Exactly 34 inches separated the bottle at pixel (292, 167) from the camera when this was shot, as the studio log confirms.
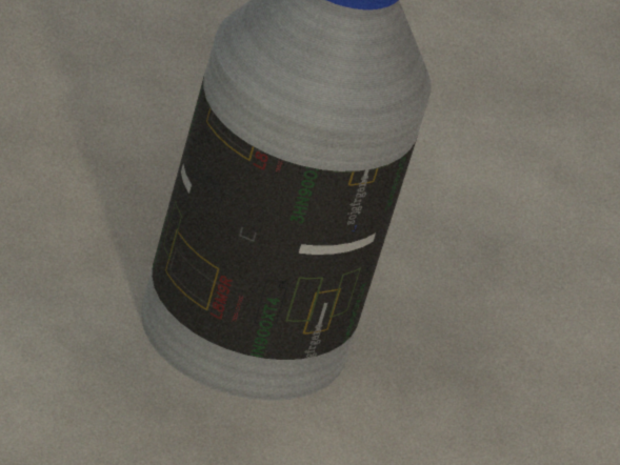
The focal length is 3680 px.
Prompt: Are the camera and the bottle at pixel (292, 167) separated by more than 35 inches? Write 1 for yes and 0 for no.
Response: 0

